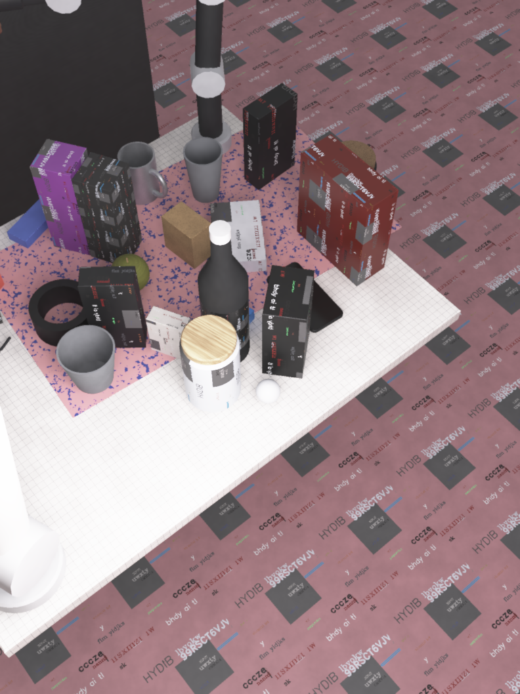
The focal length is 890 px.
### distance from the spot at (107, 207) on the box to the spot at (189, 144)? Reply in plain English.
Measured point to point, the spot at (107, 207) on the box and the spot at (189, 144) are 0.8 feet apart.

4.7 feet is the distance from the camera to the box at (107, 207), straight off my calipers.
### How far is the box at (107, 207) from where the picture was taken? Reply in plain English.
The depth of the box at (107, 207) is 4.7 feet.

